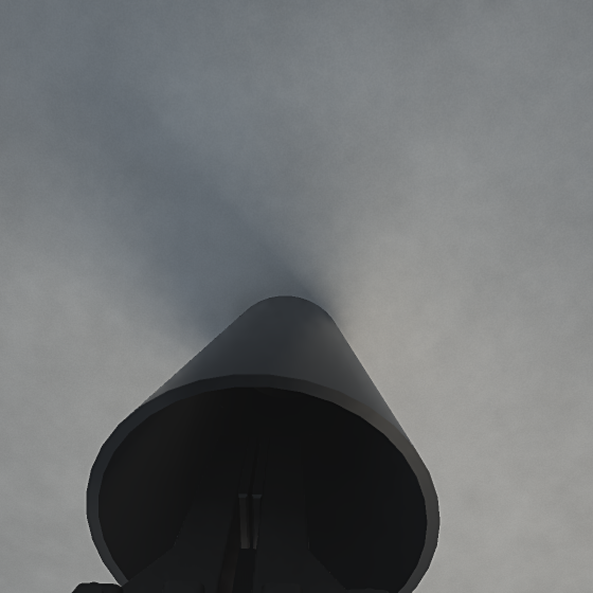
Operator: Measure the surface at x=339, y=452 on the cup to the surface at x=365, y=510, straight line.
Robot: Measured point to point, the surface at x=339, y=452 on the cup and the surface at x=365, y=510 are 1 inch apart.
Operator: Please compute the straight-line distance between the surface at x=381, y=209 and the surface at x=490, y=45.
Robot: A straight line from the surface at x=381, y=209 to the surface at x=490, y=45 would be 3 inches long.
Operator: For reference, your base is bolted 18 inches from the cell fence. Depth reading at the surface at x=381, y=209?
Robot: Seen from the camera, the surface at x=381, y=209 lies at a depth of 6 inches.
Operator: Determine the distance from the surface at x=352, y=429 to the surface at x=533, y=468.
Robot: The surface at x=352, y=429 and the surface at x=533, y=468 are 5 inches apart.
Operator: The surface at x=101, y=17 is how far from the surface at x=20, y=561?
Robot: The vector from the surface at x=20, y=561 to the surface at x=101, y=17 has a length of 13 inches.
